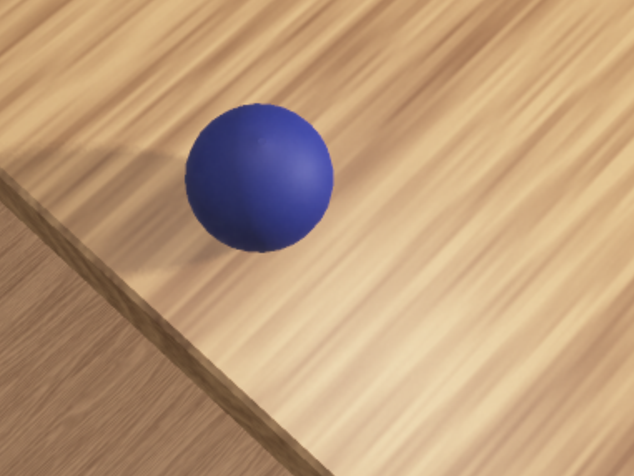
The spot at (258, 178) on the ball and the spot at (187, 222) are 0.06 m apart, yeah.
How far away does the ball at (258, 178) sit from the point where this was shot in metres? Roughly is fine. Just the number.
0.4

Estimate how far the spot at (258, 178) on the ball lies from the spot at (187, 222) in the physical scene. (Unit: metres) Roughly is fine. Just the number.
0.06

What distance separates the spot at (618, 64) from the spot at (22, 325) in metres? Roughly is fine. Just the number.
1.27

